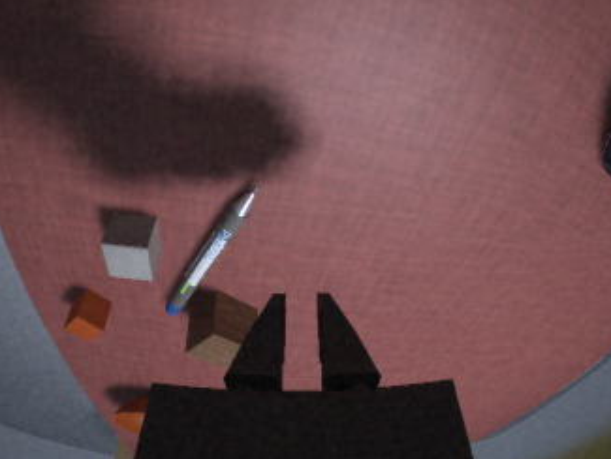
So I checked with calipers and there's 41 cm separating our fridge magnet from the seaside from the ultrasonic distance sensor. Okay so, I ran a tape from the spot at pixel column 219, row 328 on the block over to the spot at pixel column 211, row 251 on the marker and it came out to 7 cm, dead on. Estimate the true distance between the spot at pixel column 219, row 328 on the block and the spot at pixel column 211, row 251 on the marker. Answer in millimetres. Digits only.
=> 70
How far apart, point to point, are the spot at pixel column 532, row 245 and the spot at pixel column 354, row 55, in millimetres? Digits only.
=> 270
